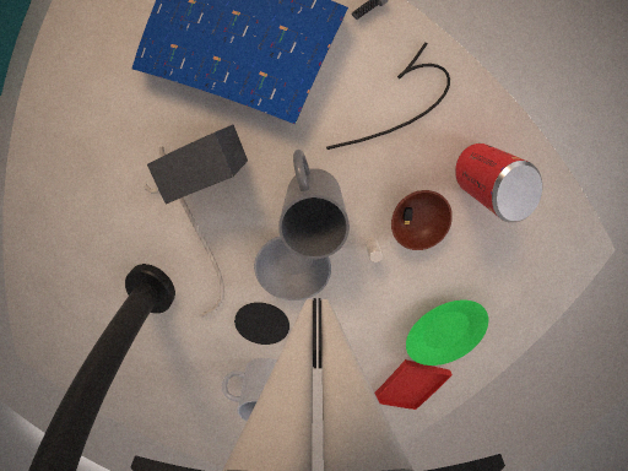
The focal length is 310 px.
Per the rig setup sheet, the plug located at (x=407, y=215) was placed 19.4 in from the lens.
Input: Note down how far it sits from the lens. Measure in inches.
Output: 19.4 in
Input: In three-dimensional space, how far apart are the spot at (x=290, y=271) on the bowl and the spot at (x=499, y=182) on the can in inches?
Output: 14.6 in
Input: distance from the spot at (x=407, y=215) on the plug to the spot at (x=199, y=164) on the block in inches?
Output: 12.9 in
